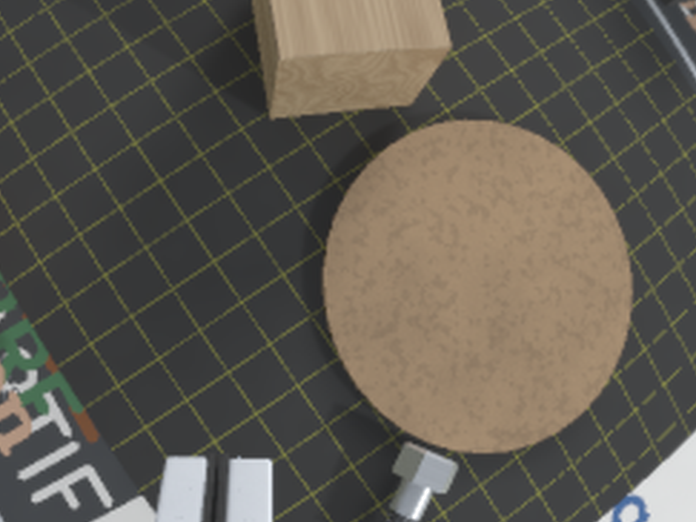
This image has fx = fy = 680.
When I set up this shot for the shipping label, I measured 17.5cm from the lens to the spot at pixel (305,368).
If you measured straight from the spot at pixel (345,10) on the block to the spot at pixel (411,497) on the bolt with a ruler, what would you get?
Approx. 11.9cm
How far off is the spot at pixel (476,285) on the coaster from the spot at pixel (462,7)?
Approx. 8.5cm
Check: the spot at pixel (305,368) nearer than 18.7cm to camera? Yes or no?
Yes
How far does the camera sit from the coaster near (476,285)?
Approx. 18.2cm
